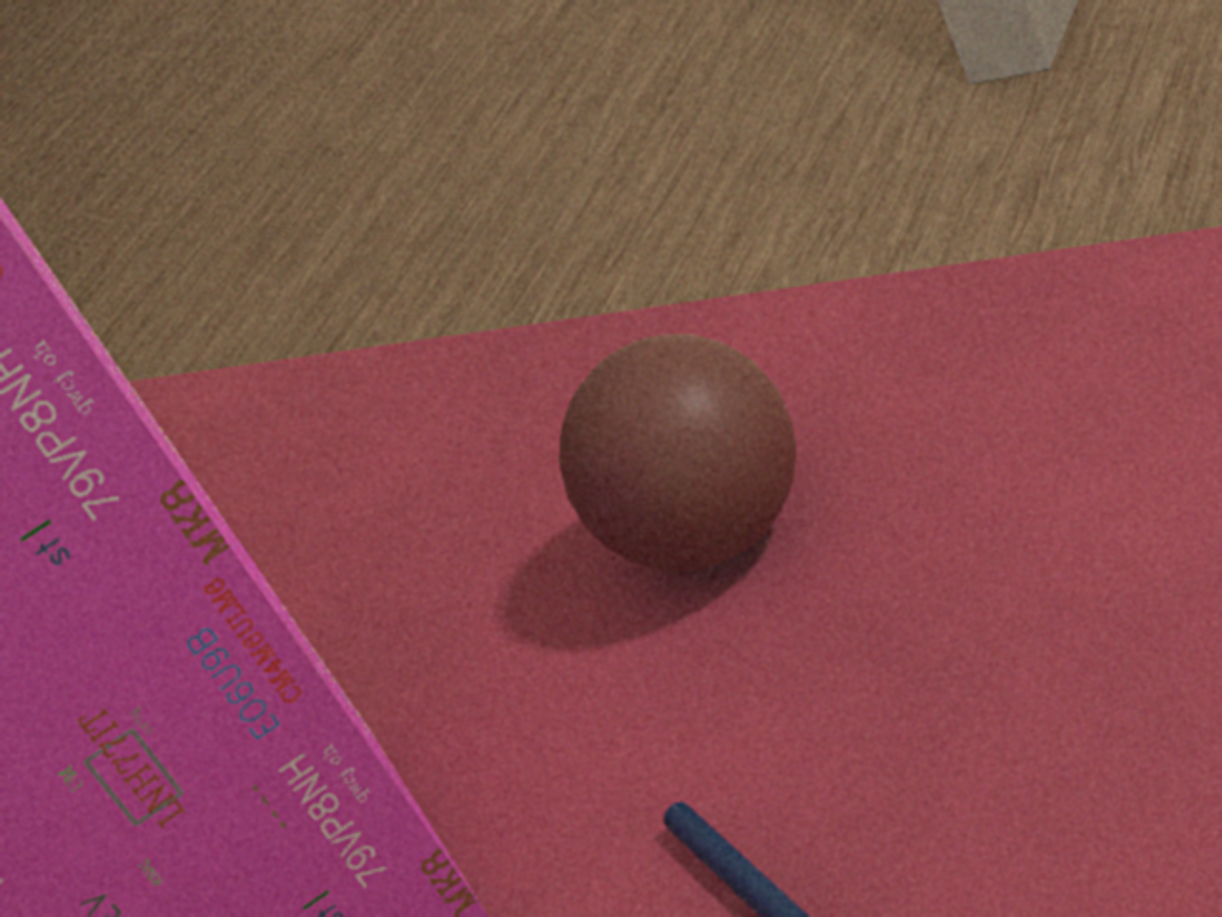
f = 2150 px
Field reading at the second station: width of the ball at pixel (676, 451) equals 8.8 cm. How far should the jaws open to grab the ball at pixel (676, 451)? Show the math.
Physical size = 8.8 cm (as stated)
There's nothing to calculate: the width is 8.8 cm.
